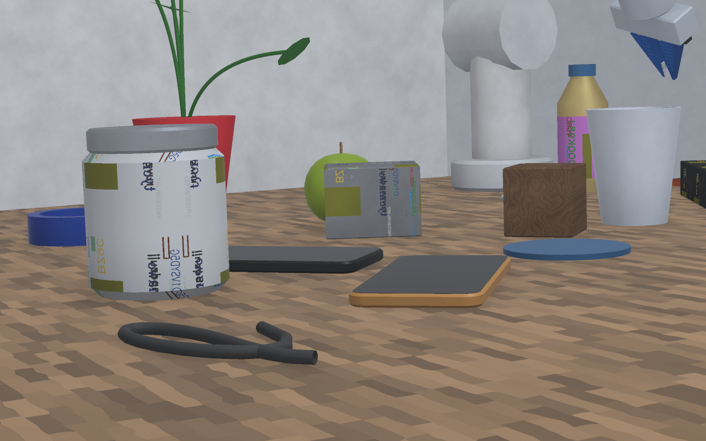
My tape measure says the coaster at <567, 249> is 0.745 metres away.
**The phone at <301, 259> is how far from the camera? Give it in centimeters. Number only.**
71.4

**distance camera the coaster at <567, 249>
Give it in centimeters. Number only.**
74.5

